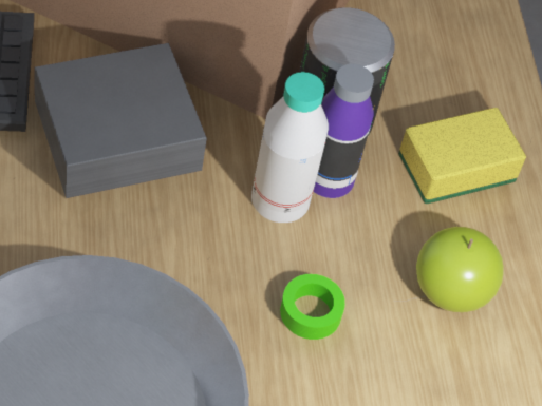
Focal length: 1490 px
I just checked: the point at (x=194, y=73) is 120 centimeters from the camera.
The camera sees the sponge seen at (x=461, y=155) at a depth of 115.9 centimeters.
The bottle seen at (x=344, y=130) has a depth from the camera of 109.4 centimeters.
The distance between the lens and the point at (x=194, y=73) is 120 centimeters.
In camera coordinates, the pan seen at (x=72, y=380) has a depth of 103.9 centimeters.
